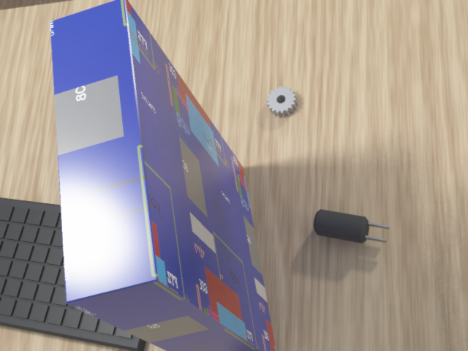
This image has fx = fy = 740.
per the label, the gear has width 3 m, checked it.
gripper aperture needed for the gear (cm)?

Roughly 3 centimetres. The 3 m figure must have the wrong number or unit.

